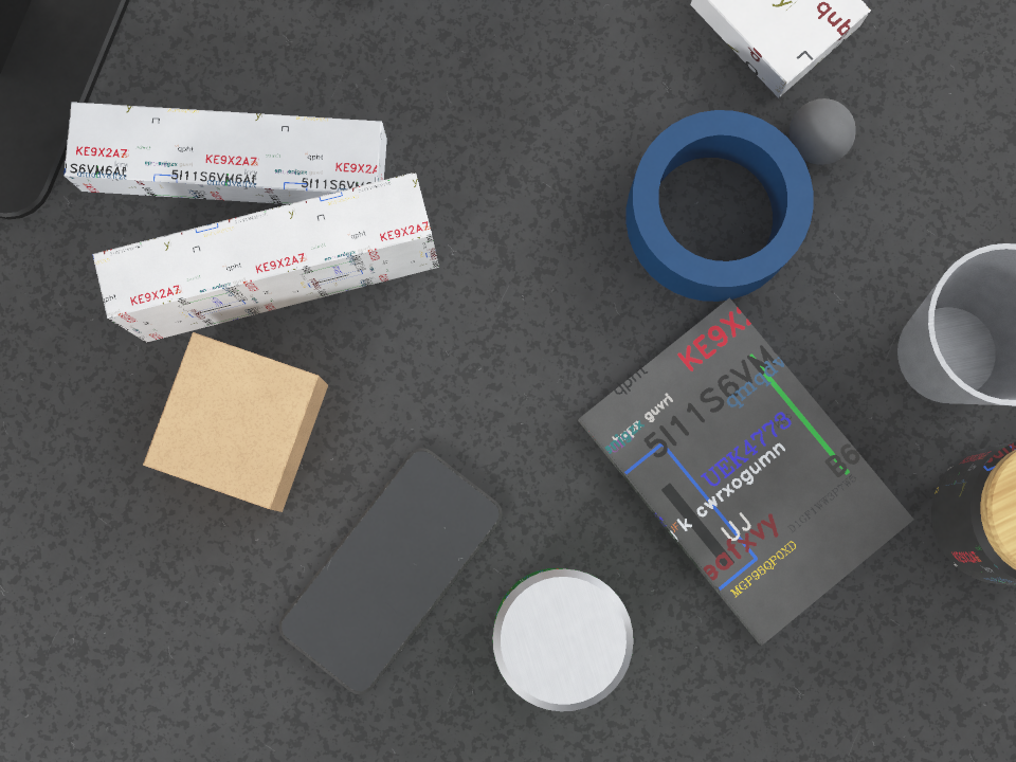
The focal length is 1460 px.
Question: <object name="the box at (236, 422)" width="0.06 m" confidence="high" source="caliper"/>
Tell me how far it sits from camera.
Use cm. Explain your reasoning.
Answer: Actual span = 6.0 cm, as given
Edges: (169, 398), (305, 447)
Span in pixels = √((305 − 169)² + (447 − 398)²) = 145 px
Distance = focal length × actual span / span in pixels = 1460 × 6.0 / 145 = 60.4 cm
